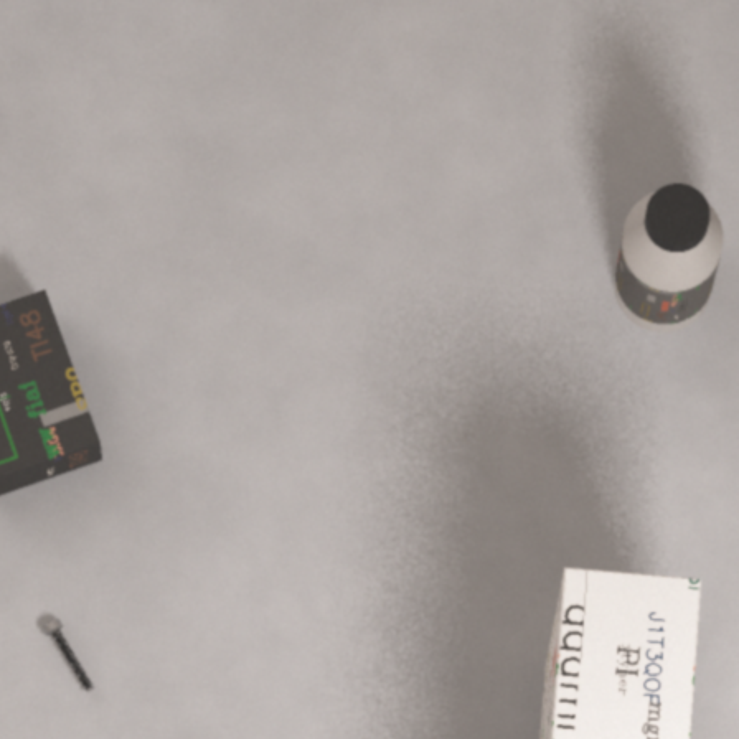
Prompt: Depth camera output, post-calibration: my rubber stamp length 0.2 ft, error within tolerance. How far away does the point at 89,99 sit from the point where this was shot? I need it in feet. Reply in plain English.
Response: The camera depth at the point at 89,99 is 9.8 ft.

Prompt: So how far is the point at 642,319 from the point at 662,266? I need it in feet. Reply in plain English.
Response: From the point at 642,319 to the point at 662,266 it is 0.3 ft.

